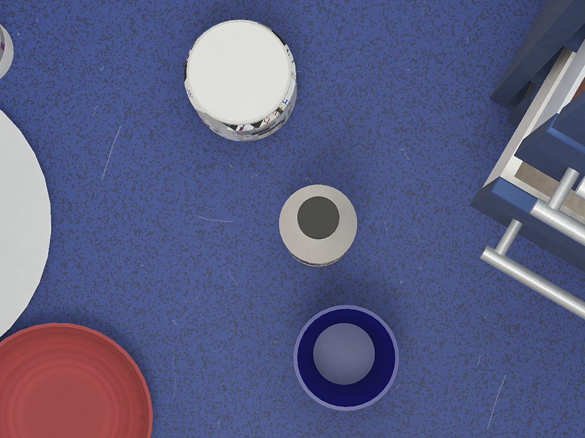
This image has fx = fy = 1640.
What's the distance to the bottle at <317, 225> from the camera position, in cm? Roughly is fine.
116

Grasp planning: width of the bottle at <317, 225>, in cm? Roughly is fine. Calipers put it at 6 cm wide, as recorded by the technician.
6

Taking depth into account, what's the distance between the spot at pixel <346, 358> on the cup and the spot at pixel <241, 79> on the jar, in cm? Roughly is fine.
27

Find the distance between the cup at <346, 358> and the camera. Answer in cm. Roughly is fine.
142

